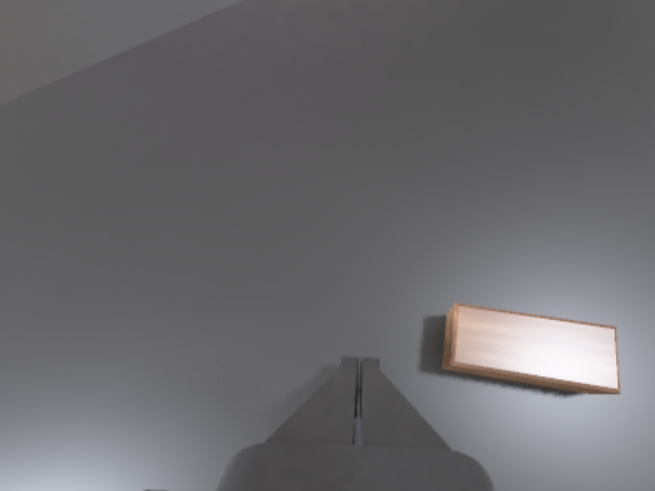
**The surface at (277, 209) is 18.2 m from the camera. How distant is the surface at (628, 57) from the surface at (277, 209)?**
~19.9 centimetres

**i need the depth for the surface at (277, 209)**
It looks closer to 18.2 centimetres, so I'd double-check that 18.2 m.

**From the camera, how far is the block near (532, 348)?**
~11.8 centimetres

